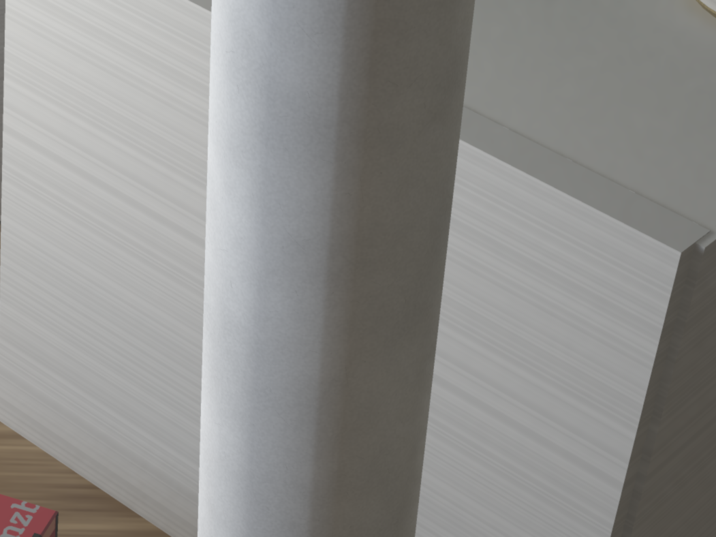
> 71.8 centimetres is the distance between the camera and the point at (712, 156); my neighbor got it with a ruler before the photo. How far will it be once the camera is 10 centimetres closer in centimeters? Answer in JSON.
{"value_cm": 61.8}
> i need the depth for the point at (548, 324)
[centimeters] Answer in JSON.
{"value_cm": 71.6}
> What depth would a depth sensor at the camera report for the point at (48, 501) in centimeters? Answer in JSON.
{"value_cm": 91.2}
